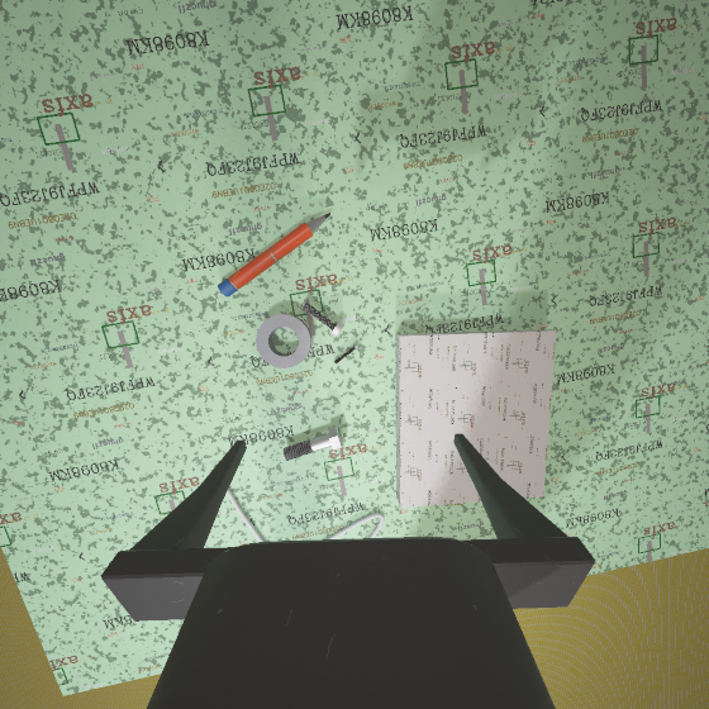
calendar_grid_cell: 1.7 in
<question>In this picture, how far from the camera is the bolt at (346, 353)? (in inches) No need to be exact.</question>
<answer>12 in</answer>
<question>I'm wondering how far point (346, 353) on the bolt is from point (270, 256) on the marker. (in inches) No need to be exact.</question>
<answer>5 in</answer>
